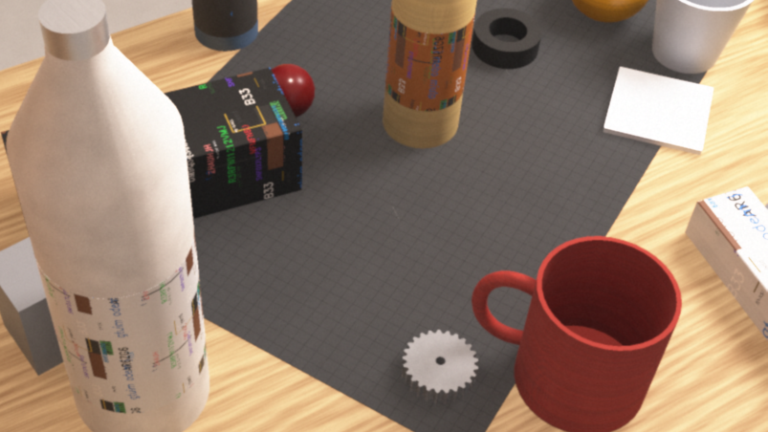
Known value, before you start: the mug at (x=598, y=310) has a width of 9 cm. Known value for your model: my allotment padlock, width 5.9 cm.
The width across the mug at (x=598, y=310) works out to 9 cm.
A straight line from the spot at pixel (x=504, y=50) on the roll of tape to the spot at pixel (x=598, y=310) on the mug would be 20.4 cm long.
